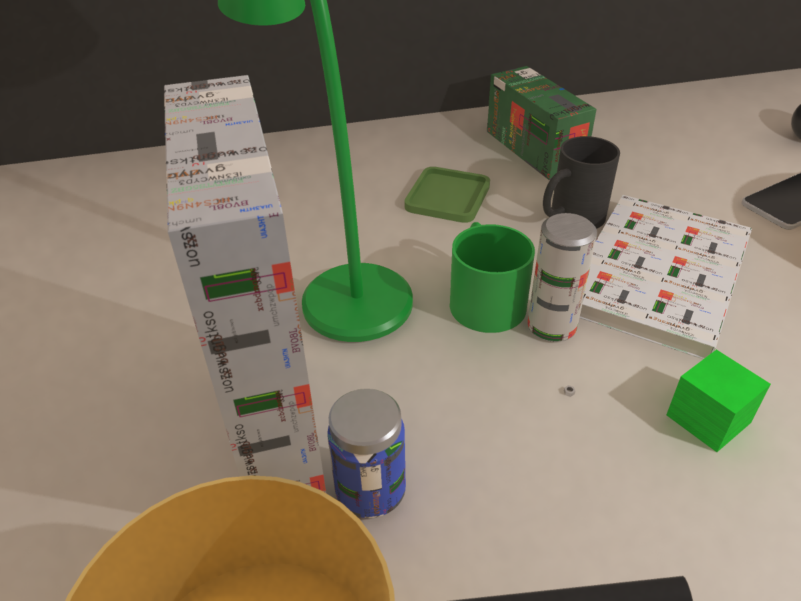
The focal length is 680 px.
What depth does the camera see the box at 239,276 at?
39.6 cm

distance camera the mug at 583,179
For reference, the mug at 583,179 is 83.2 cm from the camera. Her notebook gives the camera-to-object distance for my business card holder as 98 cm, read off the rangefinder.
83.2 cm

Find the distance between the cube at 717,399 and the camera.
59.6 cm

